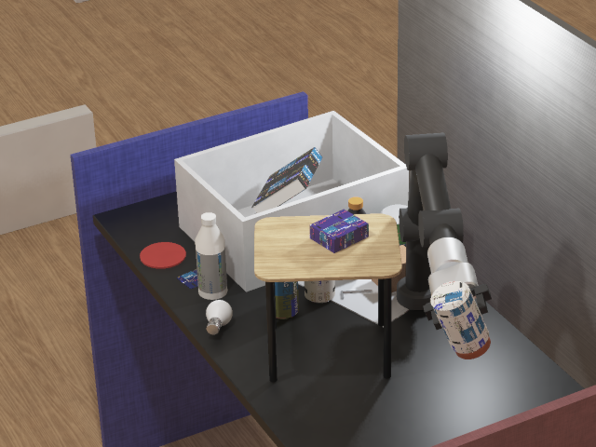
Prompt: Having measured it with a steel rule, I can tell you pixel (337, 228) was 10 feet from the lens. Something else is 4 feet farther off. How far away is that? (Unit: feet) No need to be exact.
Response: 14 feet.

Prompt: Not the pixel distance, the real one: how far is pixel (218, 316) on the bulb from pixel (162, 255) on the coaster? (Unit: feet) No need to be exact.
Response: 1 foot.

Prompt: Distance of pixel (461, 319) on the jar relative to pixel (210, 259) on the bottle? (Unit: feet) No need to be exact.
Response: 2 feet.

